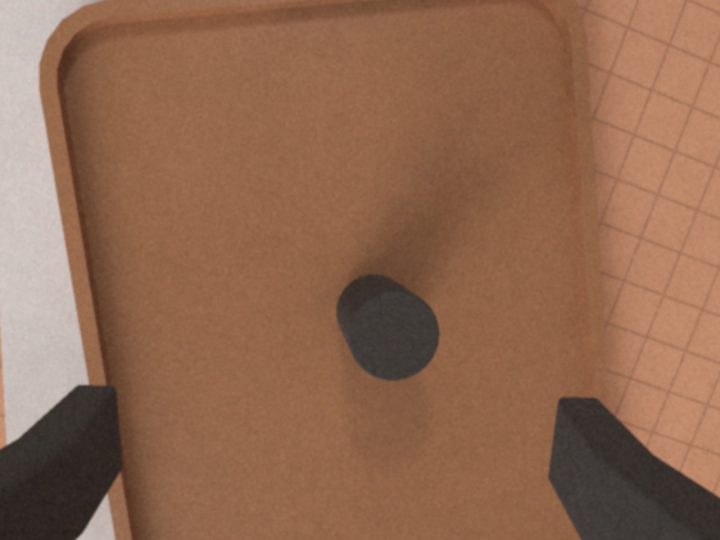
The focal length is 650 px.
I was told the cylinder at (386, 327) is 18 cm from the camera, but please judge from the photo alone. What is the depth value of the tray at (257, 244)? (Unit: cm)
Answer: 24.6 cm
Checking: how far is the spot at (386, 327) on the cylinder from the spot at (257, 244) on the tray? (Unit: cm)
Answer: 6.9 cm
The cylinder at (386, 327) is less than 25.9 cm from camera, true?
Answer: yes
